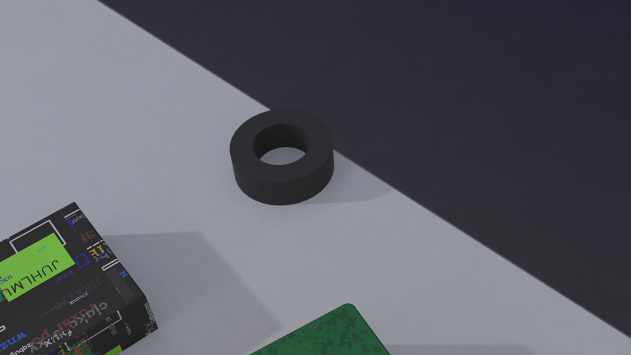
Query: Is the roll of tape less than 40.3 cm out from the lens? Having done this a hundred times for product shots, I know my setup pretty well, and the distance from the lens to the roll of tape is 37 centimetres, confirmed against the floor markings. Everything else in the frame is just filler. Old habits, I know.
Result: Yes
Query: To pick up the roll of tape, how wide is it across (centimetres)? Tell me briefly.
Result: 5 cm wide.
